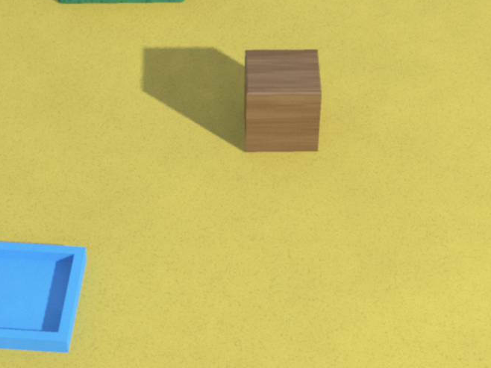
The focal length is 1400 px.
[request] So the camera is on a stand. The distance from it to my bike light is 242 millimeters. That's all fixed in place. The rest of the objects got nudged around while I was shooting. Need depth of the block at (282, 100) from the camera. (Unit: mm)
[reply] 943 millimeters
